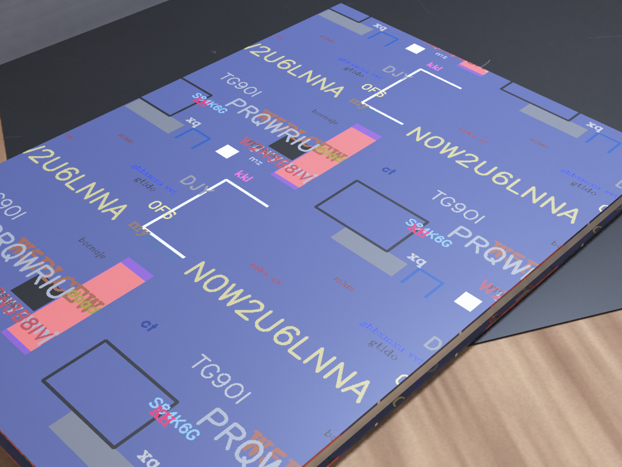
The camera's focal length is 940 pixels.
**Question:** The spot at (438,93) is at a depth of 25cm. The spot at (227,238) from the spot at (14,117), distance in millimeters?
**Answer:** ~82 millimeters.

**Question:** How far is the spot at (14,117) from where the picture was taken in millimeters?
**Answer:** ~249 millimeters.

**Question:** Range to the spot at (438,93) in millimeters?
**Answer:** 250 millimeters.

